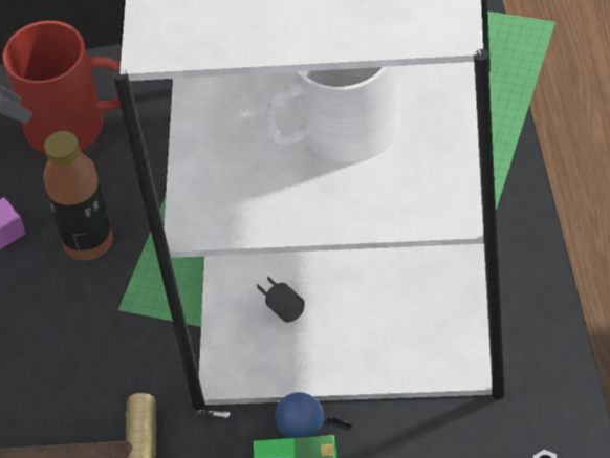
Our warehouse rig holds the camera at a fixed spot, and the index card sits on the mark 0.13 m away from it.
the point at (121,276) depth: 2.22 m
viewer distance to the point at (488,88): 1.76 m
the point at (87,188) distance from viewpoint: 2.16 m
